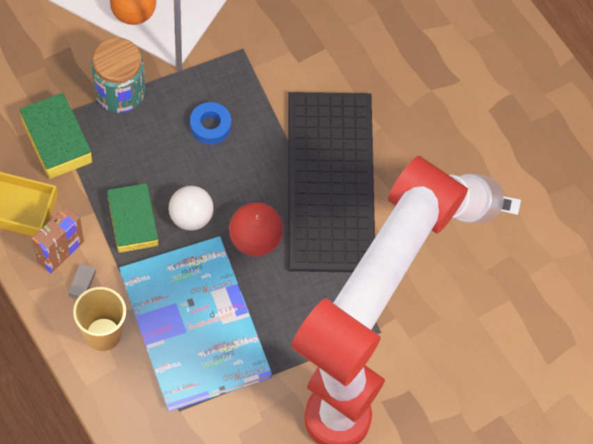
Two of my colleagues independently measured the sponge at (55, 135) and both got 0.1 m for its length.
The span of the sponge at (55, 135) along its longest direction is 0.1 m.
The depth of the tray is 2.04 m.
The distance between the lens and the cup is 1.97 m.
